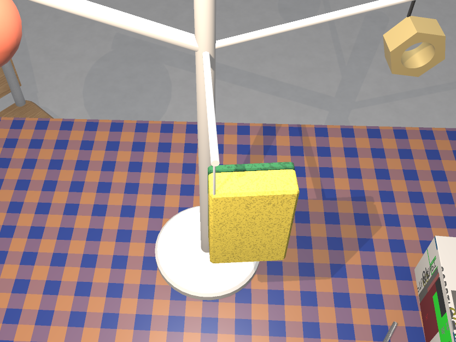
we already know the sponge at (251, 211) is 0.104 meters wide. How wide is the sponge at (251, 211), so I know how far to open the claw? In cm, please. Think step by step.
Real span ~ 10.4 cm (your figure)
Answer: 10.4 cm
